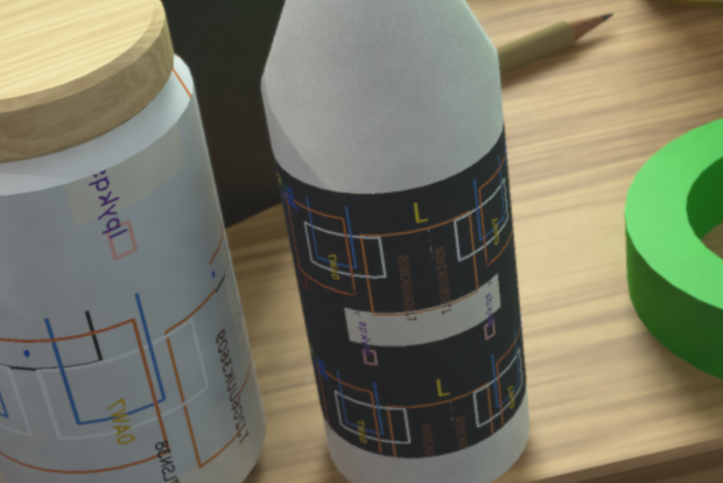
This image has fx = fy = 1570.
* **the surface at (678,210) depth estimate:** 44 cm
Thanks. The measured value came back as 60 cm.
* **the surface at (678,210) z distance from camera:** 60 cm
